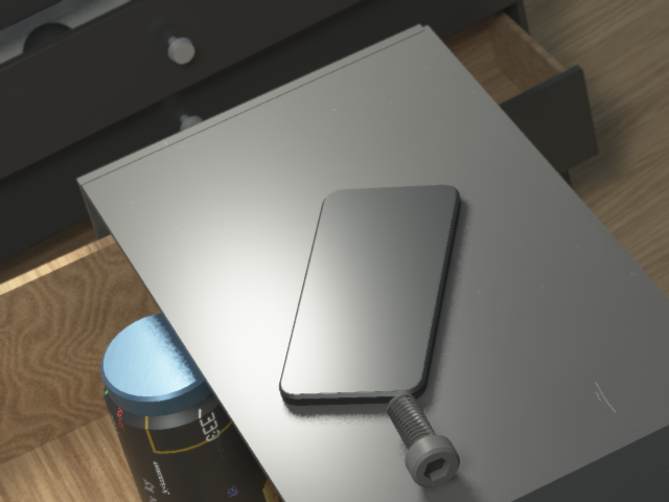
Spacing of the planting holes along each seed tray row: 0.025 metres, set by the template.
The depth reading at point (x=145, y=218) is 1.57 metres.
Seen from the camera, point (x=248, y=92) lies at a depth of 3.15 metres.
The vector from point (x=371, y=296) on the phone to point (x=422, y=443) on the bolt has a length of 0.13 metres.
